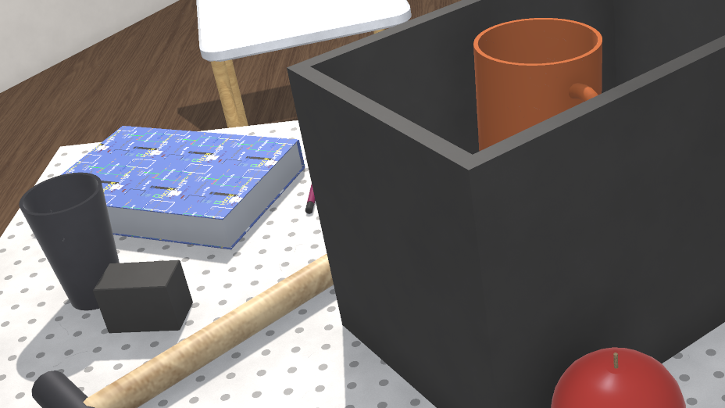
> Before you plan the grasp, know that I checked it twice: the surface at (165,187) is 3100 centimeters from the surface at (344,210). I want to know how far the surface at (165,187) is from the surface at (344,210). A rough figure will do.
About 32 centimeters, going by the photo. Is 3100 centimeters a typo?
